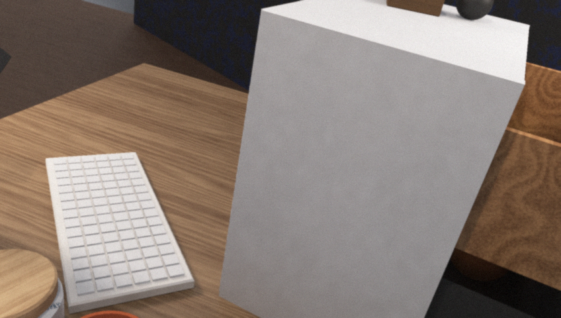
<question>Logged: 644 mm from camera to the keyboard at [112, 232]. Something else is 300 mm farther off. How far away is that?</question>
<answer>944 mm.</answer>
